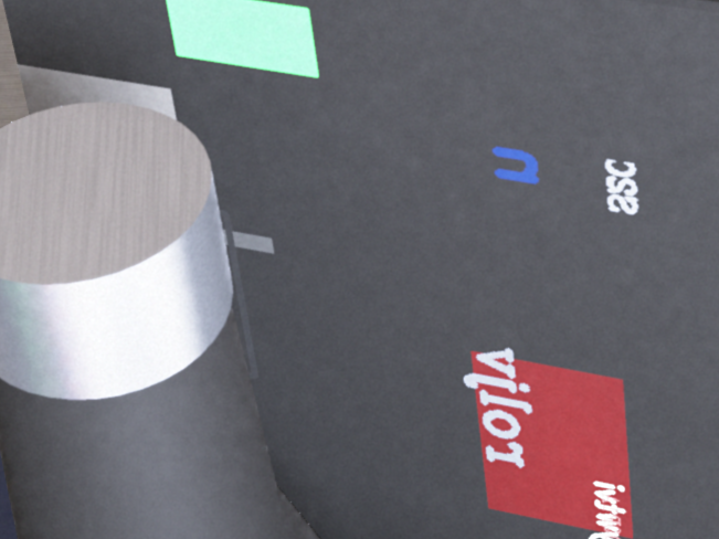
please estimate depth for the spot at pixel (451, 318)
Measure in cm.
36.2 cm
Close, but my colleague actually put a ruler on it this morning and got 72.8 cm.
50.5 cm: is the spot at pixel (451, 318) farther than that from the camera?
Yes
